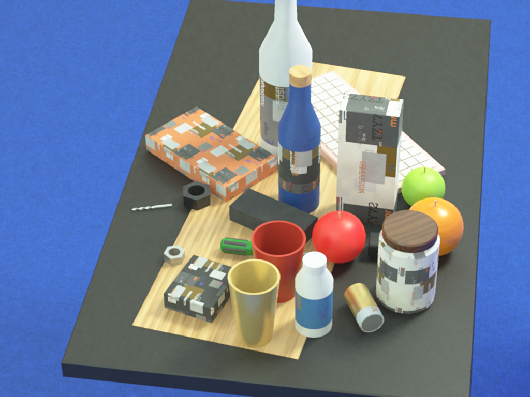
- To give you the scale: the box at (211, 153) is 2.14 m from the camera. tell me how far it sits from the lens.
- It's 2.14 m.
